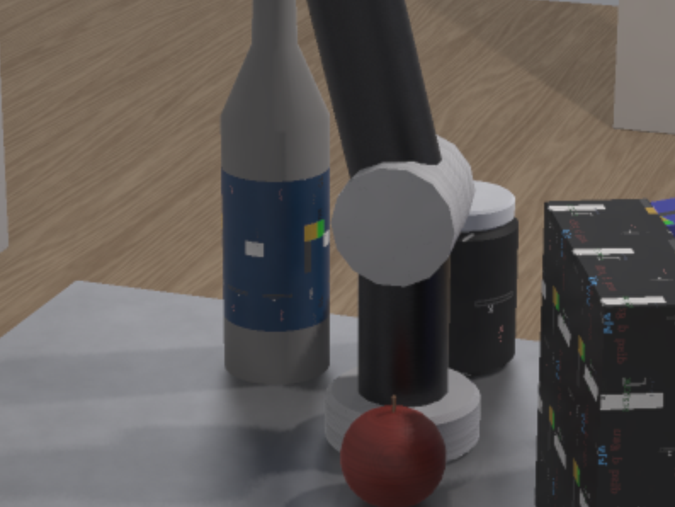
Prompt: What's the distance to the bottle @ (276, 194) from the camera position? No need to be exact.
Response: About 143 cm

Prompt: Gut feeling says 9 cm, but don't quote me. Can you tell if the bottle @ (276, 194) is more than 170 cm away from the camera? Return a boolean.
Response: False

